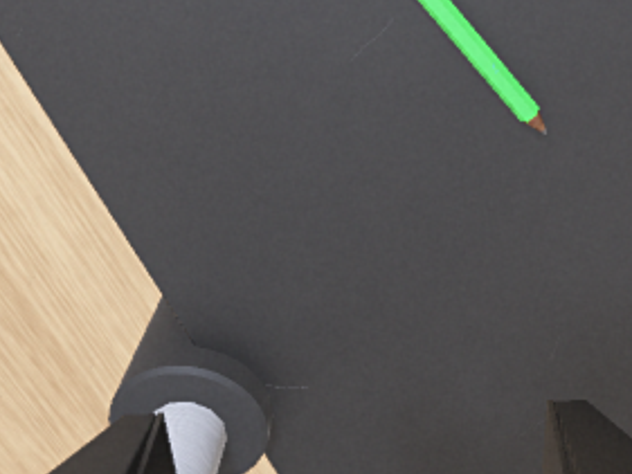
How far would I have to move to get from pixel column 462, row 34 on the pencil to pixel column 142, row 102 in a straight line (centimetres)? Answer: The 3D distance between pixel column 462, row 34 on the pencil and pixel column 142, row 102 comes to 15.6 cm.
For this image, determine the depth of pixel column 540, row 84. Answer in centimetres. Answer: Seen from the camera, pixel column 540, row 84 lies at a depth of 40 cm.
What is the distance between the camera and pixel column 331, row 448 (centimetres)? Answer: The depth of pixel column 331, row 448 is 52.9 cm.
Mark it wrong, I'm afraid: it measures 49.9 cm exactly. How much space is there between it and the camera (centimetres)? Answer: Relative to the camera, pixel column 331, row 448 sits at a depth of 49.9 cm.
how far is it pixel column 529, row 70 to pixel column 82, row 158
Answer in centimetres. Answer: The vector from pixel column 529, row 70 to pixel column 82, row 158 has a length of 21 cm.
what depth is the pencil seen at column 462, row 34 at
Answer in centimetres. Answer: The range from the camera to the pencil seen at column 462, row 34 is 36.1 cm.
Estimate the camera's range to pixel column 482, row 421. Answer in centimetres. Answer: In camera coordinates, pixel column 482, row 421 has a depth of 47.8 cm.
